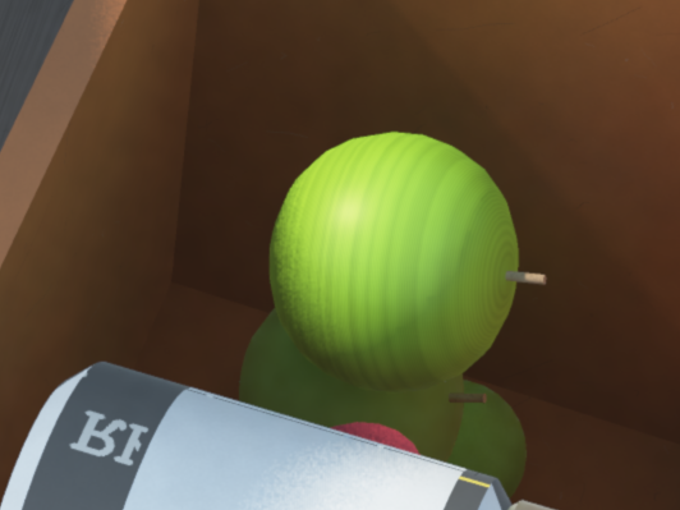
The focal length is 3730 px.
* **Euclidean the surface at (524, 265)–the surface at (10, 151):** 22.8 centimeters.
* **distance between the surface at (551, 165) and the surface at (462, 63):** 4.4 centimeters.
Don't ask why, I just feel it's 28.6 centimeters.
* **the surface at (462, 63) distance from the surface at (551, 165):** 4.4 centimeters.
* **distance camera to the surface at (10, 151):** 90 centimeters.
